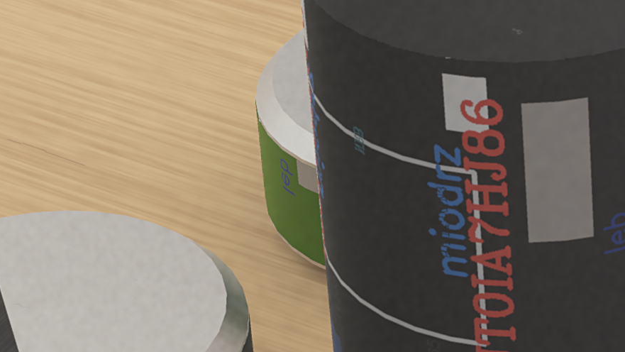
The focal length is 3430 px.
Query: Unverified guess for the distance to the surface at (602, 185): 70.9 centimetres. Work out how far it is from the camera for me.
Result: 54.3 centimetres, roughly.
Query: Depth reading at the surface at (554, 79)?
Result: Looks like 53.2 centimetres.
